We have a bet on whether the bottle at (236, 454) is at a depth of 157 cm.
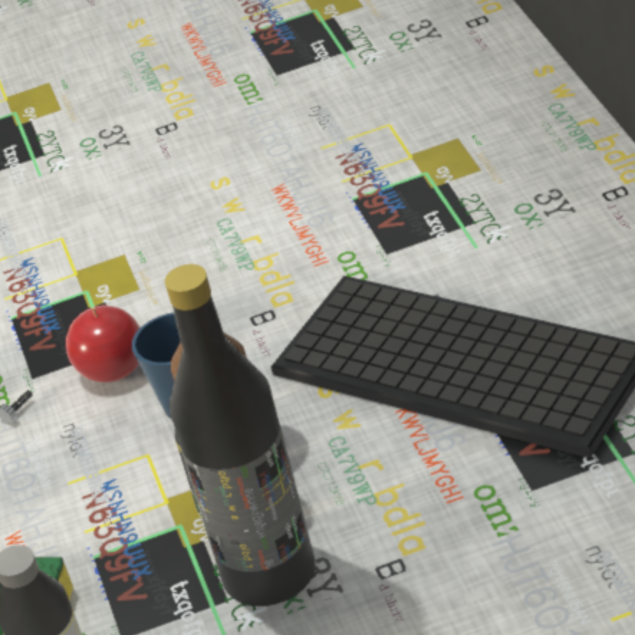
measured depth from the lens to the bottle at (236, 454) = 150 cm
